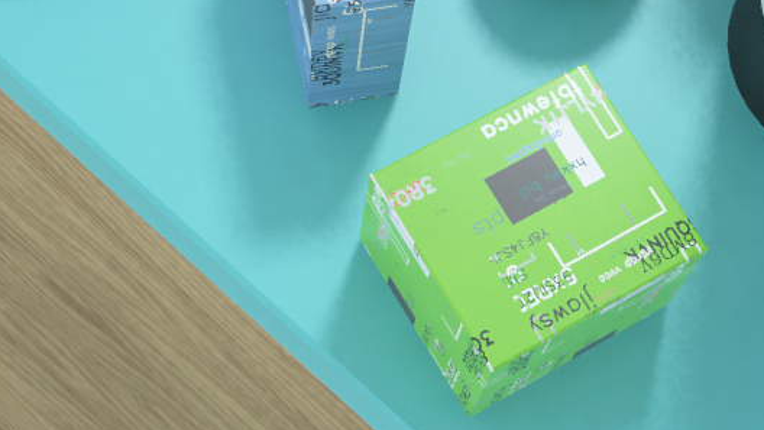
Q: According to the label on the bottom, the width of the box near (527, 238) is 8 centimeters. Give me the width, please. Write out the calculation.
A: Physical span ≈ 8.0 cm (from the question)
So the width is 8.0 cm.
